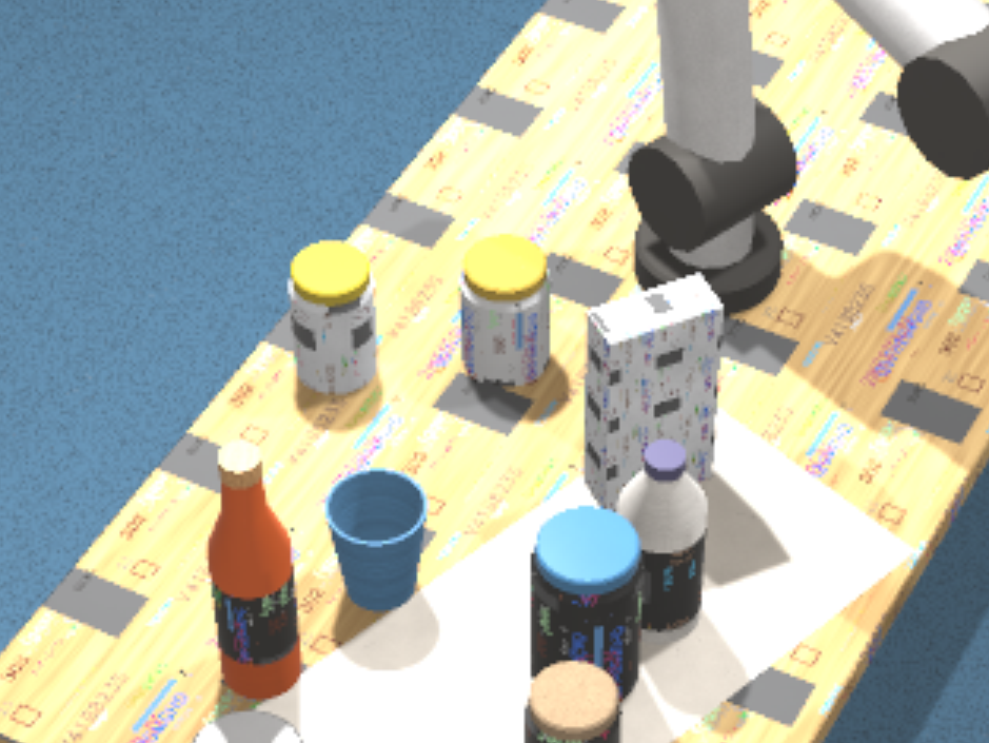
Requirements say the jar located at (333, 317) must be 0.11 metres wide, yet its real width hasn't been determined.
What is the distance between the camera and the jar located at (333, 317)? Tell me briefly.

Around 2.33 metres.

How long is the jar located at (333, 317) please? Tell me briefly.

It's about 0.12 metres long.

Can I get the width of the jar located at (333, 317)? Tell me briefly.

Maybe 0.06 metres.

